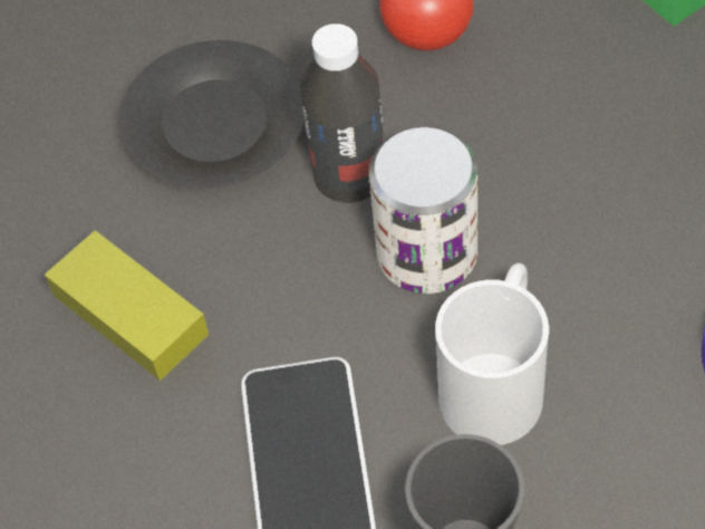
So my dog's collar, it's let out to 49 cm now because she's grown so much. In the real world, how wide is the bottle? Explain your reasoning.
Distance from the camera ≈ 114.4 cm
Edge pixels: (305, 118), (380, 108)
Span in the image = √((380 - 305)² + (118 - 108)²) = 76 px
Focal length ≈ 1610 px
True span = distance from the camera × span in the image / focal length = 114.4 × 76 / 1610 = 5.4 cm
